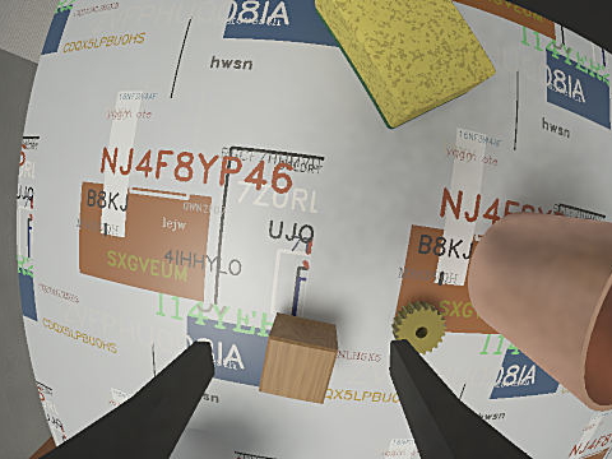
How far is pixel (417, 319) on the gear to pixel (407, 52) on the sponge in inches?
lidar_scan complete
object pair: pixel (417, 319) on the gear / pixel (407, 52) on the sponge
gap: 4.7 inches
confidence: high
4.7 inches
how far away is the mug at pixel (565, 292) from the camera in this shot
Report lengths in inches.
approx. 3.2 inches
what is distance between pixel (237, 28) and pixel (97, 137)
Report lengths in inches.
approx. 3.8 inches
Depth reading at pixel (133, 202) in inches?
approx. 6.2 inches
